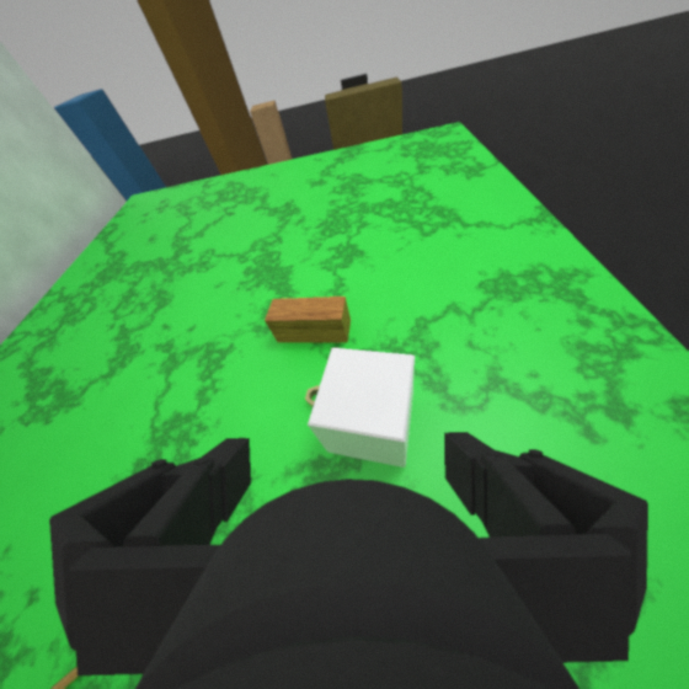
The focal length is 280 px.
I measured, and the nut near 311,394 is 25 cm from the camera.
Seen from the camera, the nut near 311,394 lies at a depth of 25 cm.
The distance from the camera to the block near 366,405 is 17.5 cm.
